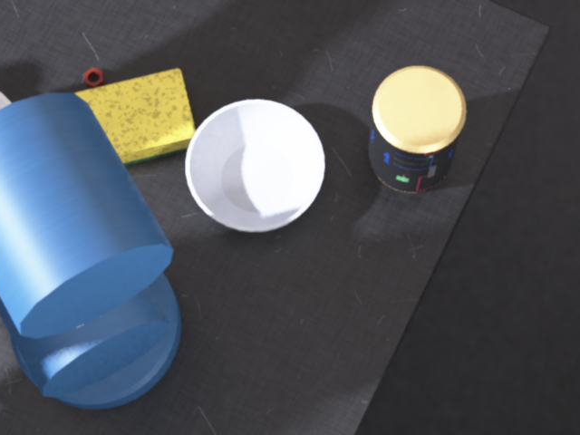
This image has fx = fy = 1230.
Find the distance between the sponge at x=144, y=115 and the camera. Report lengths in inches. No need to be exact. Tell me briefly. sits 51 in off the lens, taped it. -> It's 51 in.
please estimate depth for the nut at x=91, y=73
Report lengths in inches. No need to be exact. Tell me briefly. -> The camera is 53 in from the nut at x=91, y=73.
